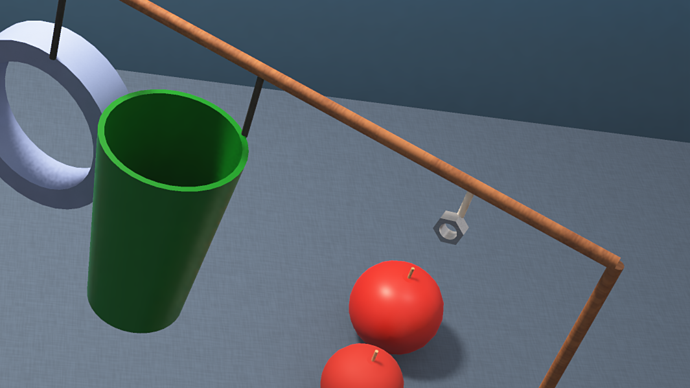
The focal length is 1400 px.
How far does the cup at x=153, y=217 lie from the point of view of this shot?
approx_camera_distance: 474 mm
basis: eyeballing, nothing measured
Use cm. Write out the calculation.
Actual span ≈ 6.2 cm
Opposite edges: (93, 207), (222, 216)
Apparent span = sqrt((222 - 93)^2 + (216 - 207)^2) = 129 px
Distance = focal length * actual span / apparent span = 1400 * 6.2 / 129 = 67.3 cm
